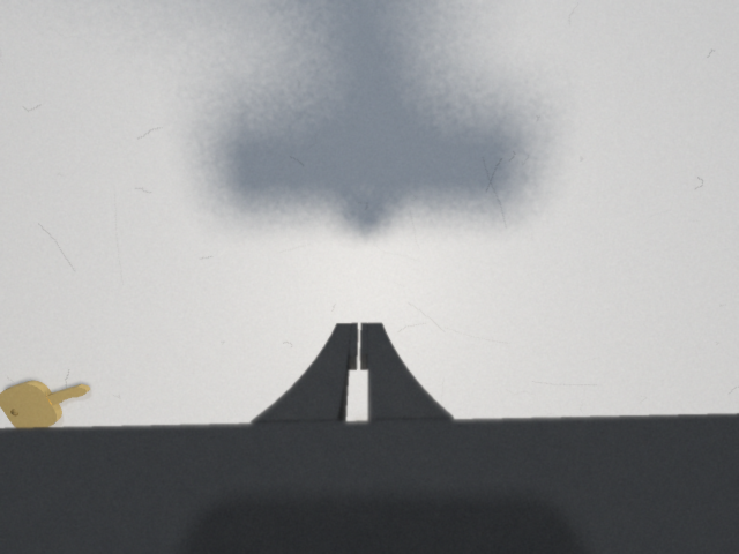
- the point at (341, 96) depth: 16.4 centimetres
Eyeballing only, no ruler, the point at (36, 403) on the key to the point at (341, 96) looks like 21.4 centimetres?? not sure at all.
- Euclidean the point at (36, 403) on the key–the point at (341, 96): 21.3 centimetres
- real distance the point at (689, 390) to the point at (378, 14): 22.9 centimetres
